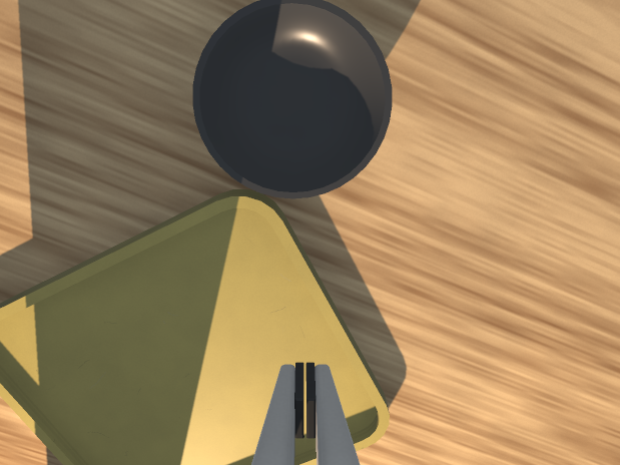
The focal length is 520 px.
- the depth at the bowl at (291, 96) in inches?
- about 9.3 inches
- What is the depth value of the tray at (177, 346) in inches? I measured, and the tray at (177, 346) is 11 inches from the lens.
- 11 inches
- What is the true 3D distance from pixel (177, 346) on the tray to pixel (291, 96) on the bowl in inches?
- about 5.7 inches
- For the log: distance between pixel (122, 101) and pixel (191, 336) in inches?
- about 4.9 inches
